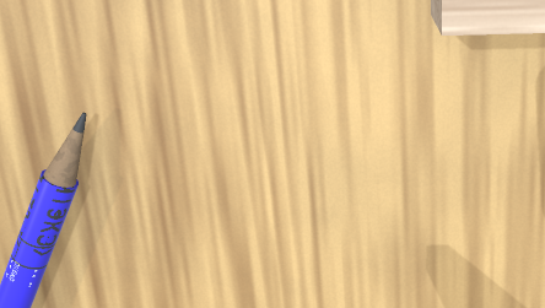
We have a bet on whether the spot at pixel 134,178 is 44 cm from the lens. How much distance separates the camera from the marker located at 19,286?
Roughly 24.2 cm from the viewpoint.
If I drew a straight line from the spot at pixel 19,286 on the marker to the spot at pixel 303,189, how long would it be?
About 9.3 cm, straight-line.
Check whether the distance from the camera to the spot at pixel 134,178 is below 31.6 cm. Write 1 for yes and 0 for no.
1
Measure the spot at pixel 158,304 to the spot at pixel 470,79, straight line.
It comes to 12.5 cm.
